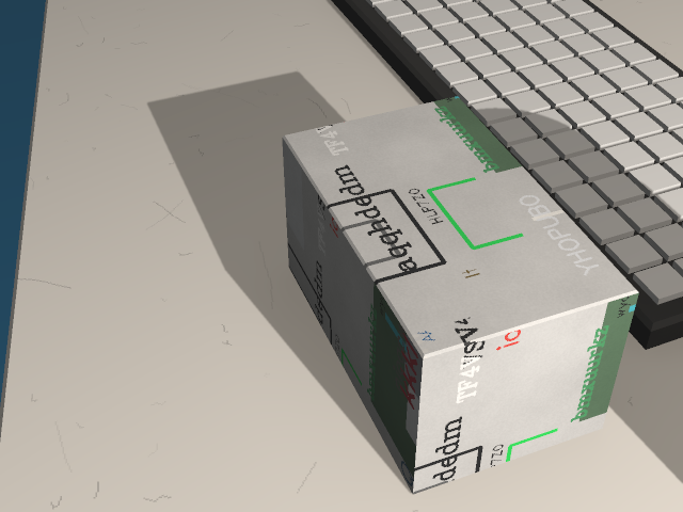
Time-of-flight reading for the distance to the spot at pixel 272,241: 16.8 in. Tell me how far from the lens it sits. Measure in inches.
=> 16.8
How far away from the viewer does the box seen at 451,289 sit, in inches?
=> 12
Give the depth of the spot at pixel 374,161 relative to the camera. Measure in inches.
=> 14
